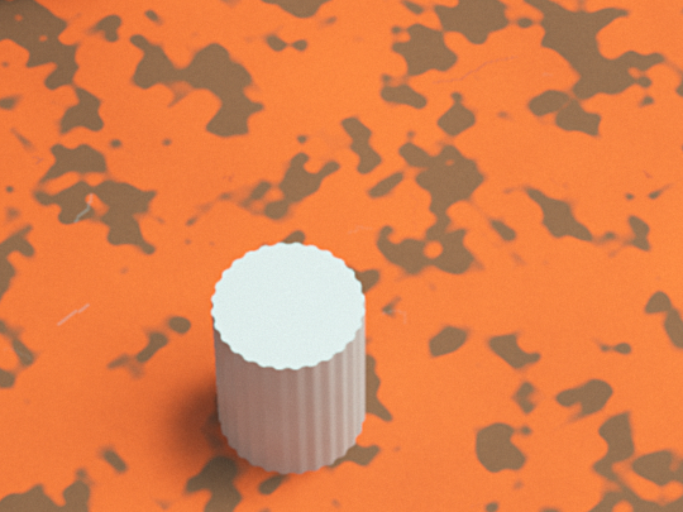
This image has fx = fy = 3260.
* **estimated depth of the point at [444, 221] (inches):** 20
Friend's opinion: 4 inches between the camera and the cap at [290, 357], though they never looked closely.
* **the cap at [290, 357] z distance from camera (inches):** 18
